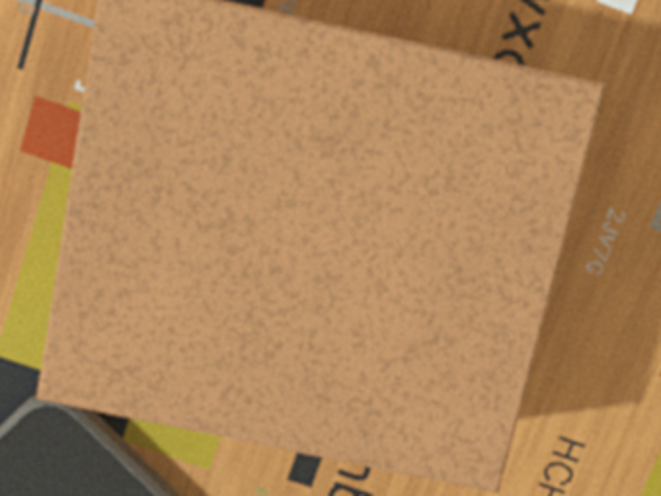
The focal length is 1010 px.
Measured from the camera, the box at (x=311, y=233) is 21 centimeters away.
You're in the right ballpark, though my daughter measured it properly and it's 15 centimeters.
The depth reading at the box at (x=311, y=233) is 15 centimeters.
